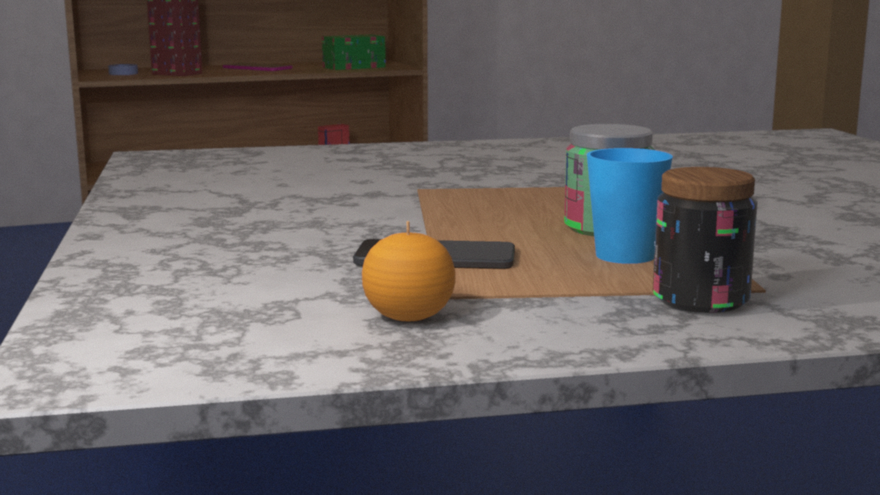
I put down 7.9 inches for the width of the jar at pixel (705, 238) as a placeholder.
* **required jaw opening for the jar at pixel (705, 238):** 2.9 inches.
